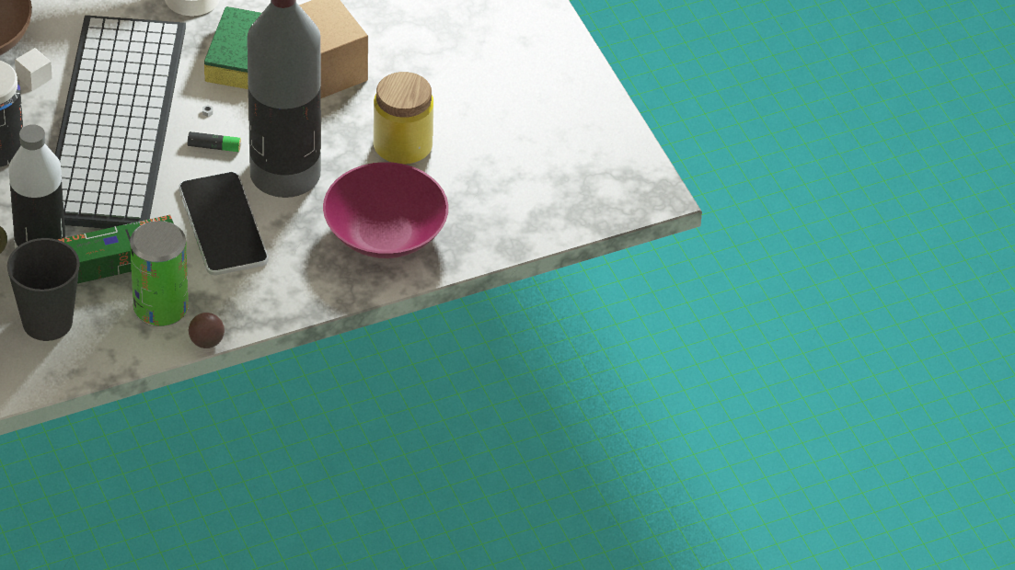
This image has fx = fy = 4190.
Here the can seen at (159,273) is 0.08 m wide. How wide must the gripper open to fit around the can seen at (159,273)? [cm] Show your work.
True size ≈ 8.0 cm (given)
So the width is 8.0 cm.
